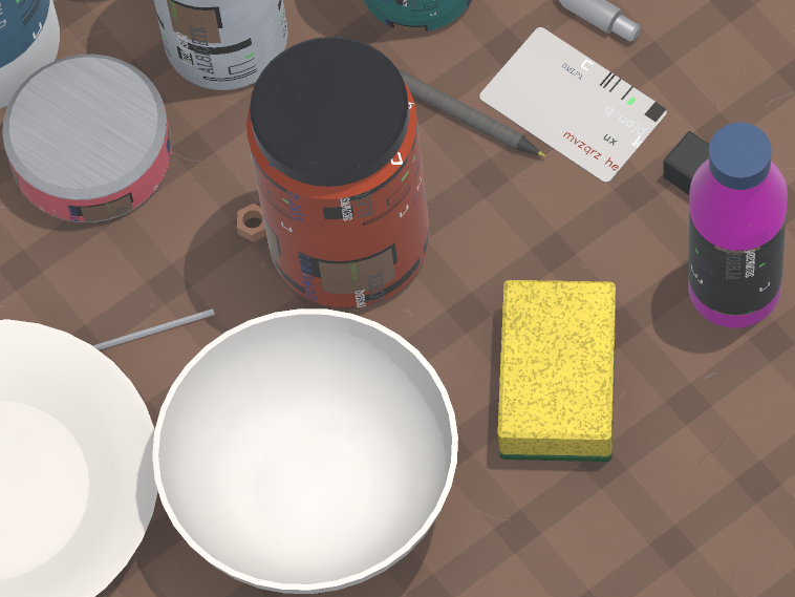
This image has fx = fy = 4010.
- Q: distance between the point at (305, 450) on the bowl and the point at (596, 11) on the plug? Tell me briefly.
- About 0.29 m apart.
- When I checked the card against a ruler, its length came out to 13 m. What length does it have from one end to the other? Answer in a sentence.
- Roughly 0.09 m. The 13 m figure must have the wrong number or unit.
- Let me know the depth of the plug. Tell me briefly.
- Close to 2.12 m.
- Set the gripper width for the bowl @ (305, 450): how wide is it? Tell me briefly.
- Approximately 0.15 m.
